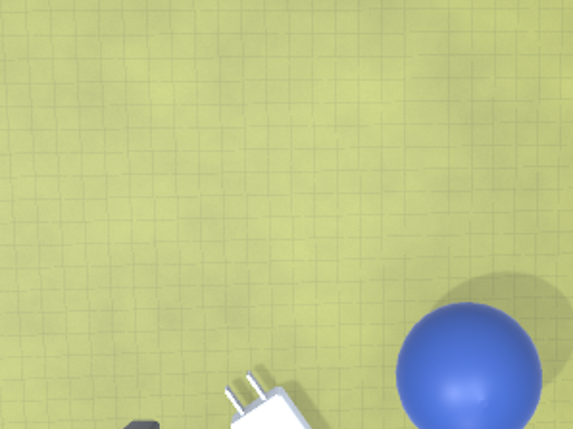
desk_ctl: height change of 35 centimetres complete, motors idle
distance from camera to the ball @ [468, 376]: 37 centimetres.
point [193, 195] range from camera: 42.2 centimetres.
